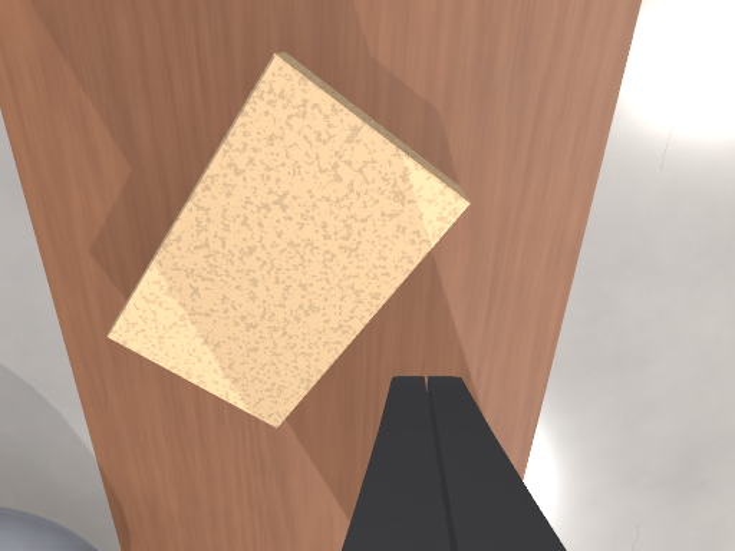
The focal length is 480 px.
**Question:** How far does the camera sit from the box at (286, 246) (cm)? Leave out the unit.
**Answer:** 16

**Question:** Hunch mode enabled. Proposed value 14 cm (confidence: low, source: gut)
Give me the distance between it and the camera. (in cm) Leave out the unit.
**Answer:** 16

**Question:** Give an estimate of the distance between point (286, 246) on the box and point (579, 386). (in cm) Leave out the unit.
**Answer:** 15

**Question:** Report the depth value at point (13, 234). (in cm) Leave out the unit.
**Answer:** 19

